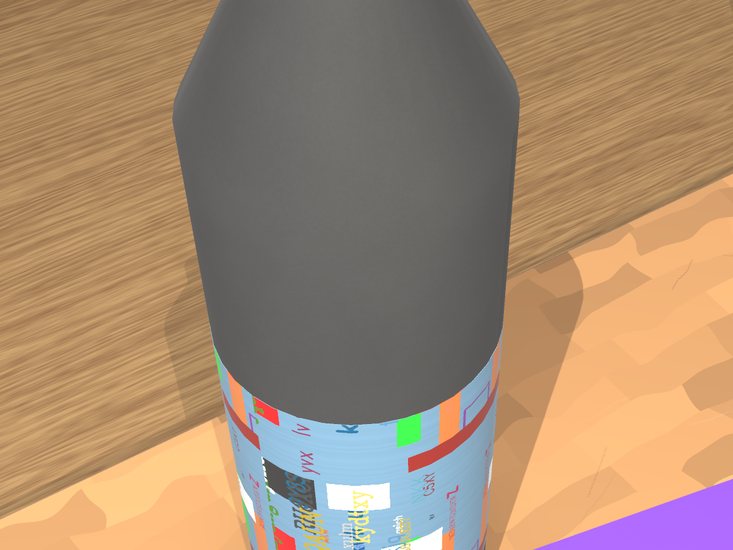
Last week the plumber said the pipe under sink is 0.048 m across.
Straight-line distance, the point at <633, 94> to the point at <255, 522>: 1.564 m.
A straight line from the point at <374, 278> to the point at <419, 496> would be 0.099 m long.
